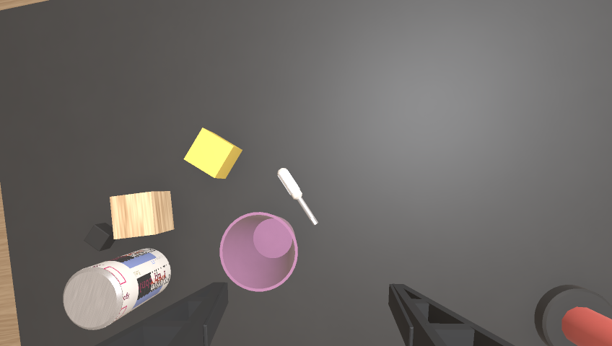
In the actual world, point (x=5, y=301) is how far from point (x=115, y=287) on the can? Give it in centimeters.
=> roughly 138.5 cm
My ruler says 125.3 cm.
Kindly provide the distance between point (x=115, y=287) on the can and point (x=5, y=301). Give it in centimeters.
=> 125.3 cm
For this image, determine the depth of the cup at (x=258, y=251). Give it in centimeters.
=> roughly 43.2 cm
